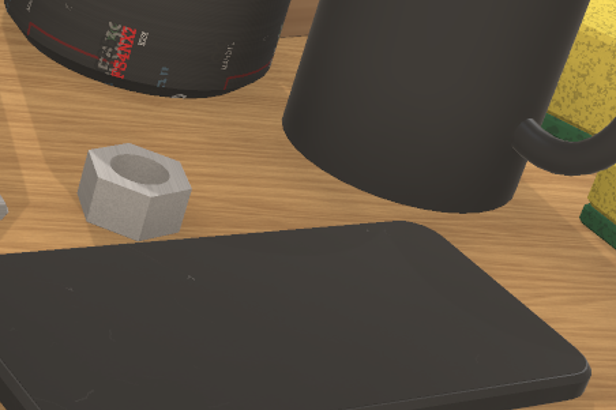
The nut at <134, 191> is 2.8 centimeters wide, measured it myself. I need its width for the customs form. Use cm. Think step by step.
True size ~ 2.8 cm (your figure)
Answer: 2.8 cm
